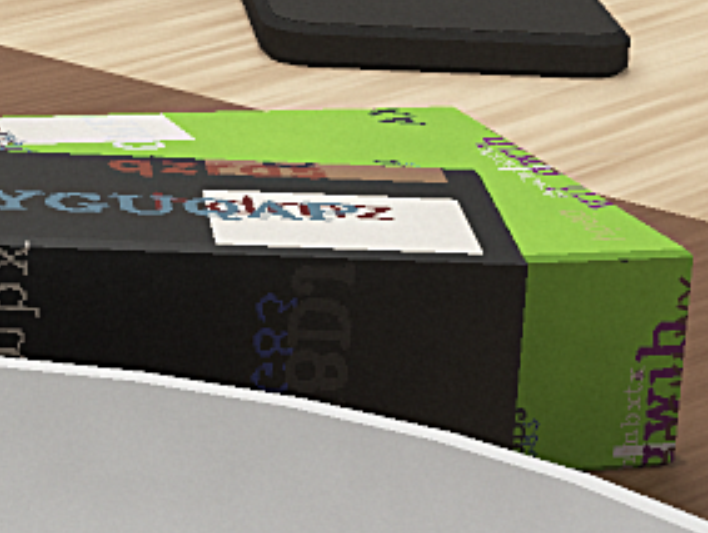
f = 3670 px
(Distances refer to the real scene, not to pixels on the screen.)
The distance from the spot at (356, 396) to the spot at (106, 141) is 10.4 cm.
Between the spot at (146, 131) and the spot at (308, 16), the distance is 18.7 cm.
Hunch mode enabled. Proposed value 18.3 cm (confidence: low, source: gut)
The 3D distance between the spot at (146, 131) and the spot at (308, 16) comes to 18.7 cm.
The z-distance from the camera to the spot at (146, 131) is 48.5 cm.
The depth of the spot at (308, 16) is 67 cm.
